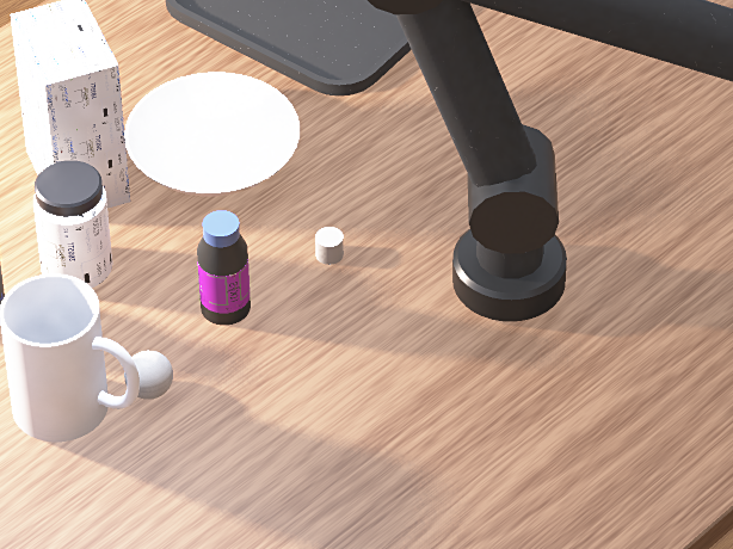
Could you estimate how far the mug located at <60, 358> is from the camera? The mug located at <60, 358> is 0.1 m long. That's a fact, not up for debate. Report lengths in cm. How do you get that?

Real size ≈ 10.0 cm (from the question)
Endpoints: (15, 286), (95, 427)
Apparent size = √((95 - 15)² + (427 - 286)²) = 162 px
Focal length ≈ 2970 px
Distance = focal length · real size / apparent size = 2970 · 10.0 / 162 = 183.3 cm
